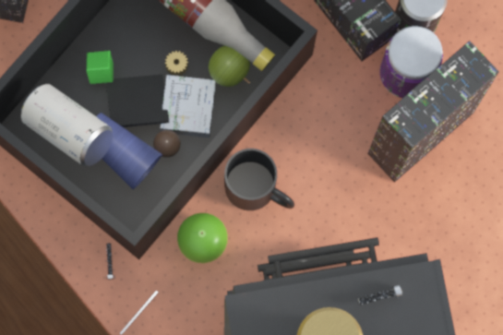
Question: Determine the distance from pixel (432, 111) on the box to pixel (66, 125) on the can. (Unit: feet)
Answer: 1.6 feet.

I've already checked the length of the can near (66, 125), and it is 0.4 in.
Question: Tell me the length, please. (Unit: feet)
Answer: About 0.4 feet, going by the photo. Is 0.4 in a typo?

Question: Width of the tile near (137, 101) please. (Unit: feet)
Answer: 0.3 feet.

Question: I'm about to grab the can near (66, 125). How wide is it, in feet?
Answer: 0.2 feet.

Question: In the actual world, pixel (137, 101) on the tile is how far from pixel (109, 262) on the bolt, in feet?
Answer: 0.8 feet.

